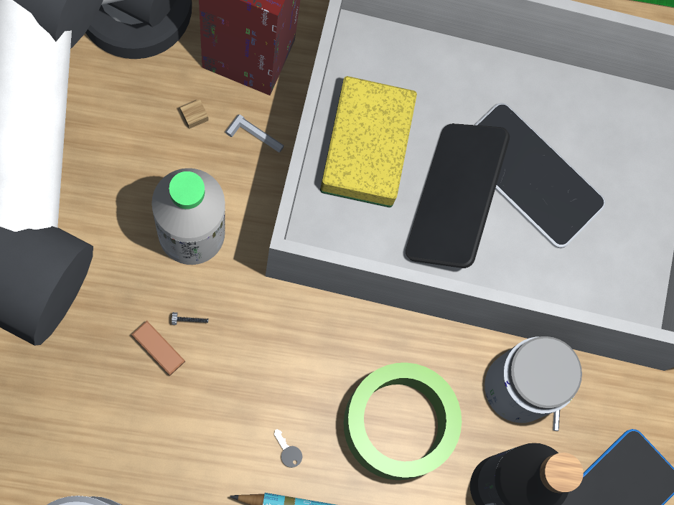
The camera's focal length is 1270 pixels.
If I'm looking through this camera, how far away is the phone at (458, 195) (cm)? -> 123.1 centimeters.
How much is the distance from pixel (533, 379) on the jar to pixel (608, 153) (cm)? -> 29.1 centimeters.
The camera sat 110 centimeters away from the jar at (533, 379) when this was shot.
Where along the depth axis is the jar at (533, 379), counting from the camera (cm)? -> 110 centimeters.
